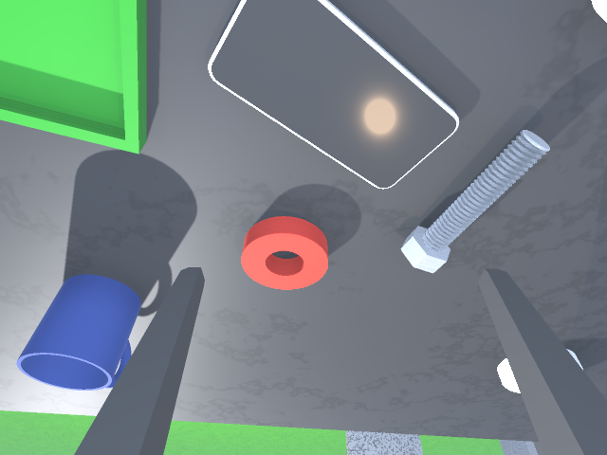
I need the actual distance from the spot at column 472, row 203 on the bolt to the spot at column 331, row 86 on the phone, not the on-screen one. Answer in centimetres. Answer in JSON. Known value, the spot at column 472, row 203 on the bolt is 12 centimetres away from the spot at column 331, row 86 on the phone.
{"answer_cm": 12}
